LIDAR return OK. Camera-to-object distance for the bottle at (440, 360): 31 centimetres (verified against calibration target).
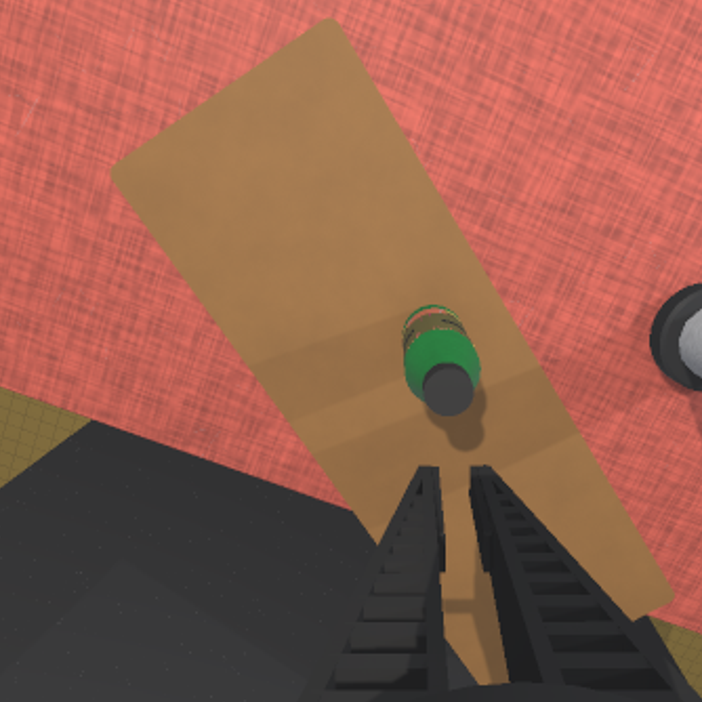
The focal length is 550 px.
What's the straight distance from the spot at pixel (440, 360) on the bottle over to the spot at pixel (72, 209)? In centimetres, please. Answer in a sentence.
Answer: The spot at pixel (440, 360) on the bottle and the spot at pixel (72, 209) are 29.3 centimetres apart.
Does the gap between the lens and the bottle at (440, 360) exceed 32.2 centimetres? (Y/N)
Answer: N
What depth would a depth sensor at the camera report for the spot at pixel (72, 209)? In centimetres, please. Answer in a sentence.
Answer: Along the camera's viewing axis, the spot at pixel (72, 209) is 41.7 centimetres out.
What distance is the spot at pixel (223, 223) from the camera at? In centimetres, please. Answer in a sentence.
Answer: The spot at pixel (223, 223) has a depth from the camera of 40.9 centimetres.
